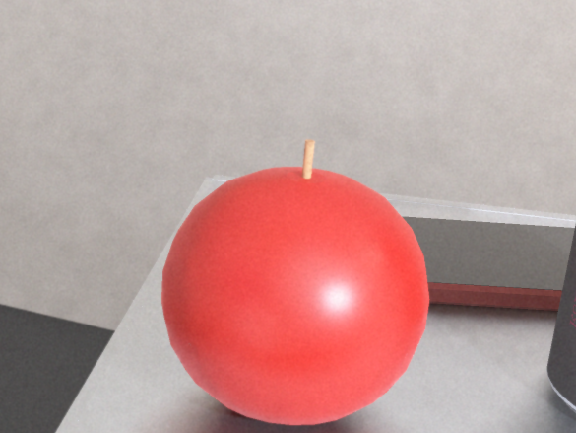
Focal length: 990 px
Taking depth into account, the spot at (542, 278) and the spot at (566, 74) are 220.8cm apart.
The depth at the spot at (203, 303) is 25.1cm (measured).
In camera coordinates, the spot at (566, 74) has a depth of 246.6cm.
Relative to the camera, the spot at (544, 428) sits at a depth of 29cm.
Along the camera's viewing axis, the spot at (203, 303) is 25.1cm out.
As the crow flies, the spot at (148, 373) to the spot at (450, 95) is 234.7cm.
